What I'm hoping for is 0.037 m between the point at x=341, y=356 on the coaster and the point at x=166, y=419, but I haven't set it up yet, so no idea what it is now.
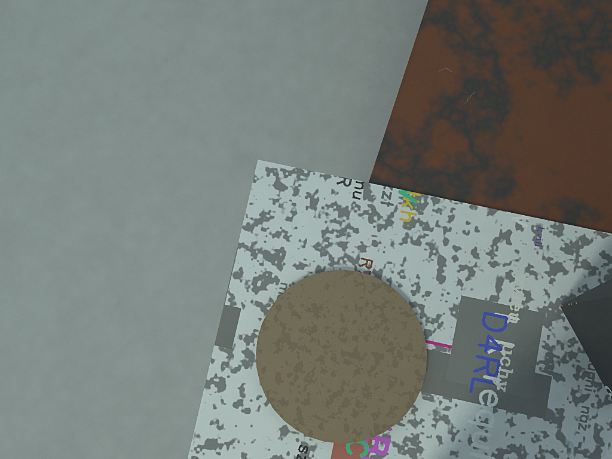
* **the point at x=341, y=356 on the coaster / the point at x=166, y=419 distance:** 0.741 m
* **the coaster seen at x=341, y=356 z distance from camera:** 0.375 m
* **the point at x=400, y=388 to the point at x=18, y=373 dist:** 0.845 m
